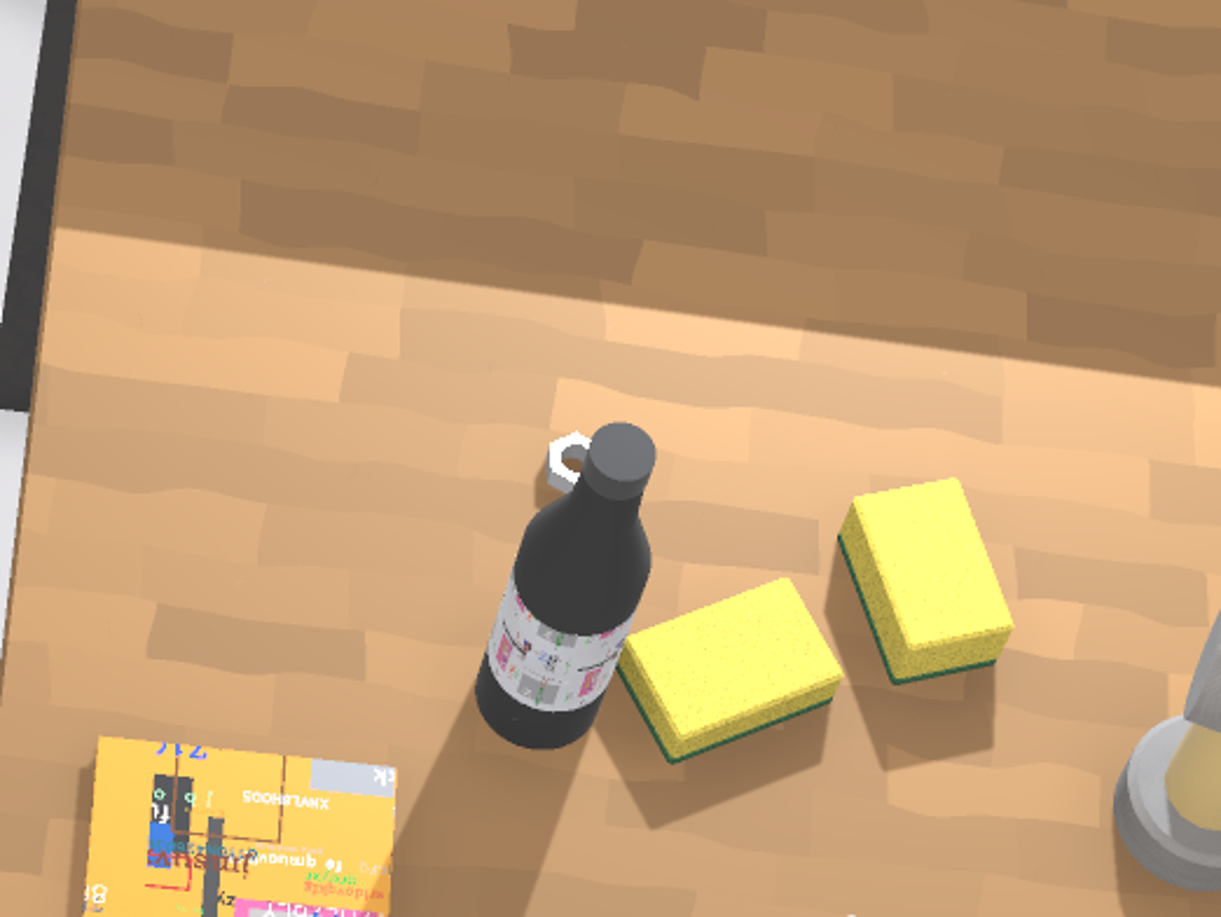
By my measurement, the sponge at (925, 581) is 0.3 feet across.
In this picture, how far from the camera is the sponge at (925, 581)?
Approximately 11.4 feet.

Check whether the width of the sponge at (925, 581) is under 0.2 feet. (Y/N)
N.

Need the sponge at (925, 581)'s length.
Approximately 0.4 feet.

